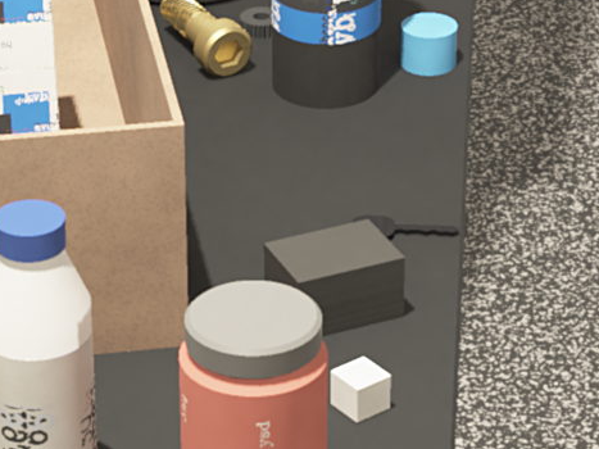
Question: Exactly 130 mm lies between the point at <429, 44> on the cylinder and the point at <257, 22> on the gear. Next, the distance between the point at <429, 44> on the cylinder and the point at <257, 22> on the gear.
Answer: 130 mm

